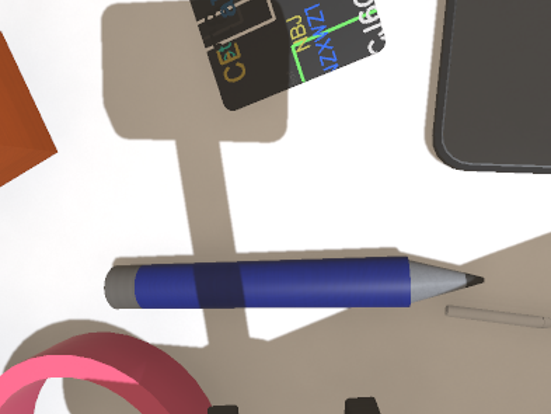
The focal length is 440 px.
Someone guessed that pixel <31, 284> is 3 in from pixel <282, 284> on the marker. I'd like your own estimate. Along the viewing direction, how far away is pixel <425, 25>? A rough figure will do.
5 in

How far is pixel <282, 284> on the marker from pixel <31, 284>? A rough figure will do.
4 in

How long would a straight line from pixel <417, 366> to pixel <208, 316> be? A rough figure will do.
3 in

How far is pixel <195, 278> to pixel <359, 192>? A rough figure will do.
2 in

